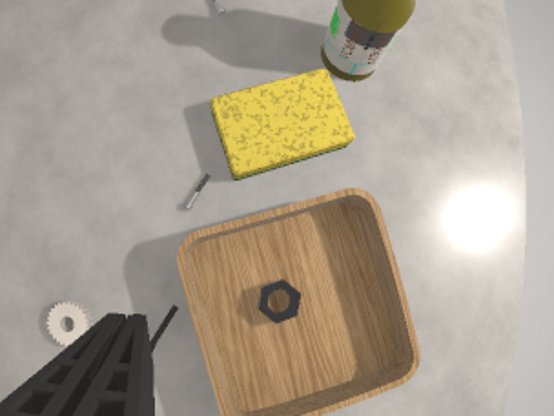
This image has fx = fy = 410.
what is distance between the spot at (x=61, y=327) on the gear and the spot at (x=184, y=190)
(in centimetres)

17

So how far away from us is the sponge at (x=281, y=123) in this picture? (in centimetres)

35

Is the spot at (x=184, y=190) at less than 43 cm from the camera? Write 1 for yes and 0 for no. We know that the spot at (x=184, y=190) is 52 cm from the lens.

0

